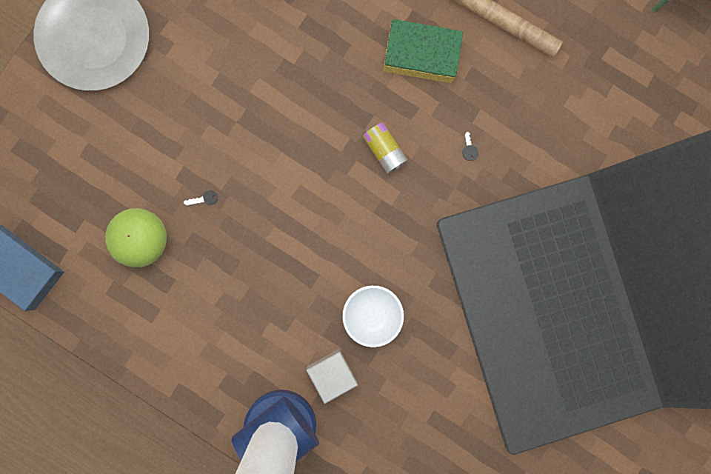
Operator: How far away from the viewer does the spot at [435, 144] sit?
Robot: about 101 centimeters
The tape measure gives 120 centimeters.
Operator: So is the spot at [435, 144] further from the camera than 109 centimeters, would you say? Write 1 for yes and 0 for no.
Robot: 1
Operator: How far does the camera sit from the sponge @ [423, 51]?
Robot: about 117 centimeters
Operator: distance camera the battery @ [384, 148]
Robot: about 116 centimeters
